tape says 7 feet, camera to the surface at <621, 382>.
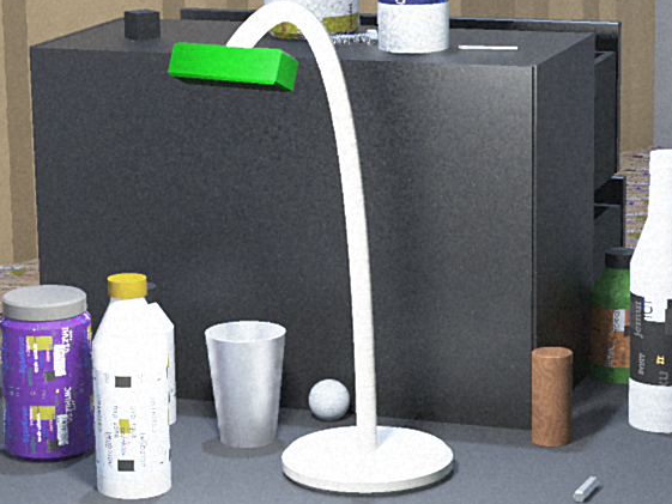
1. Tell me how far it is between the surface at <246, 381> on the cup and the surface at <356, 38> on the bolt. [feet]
1 foot.
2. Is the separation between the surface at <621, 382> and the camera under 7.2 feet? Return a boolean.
True
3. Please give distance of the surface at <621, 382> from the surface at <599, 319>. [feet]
0.2 feet.
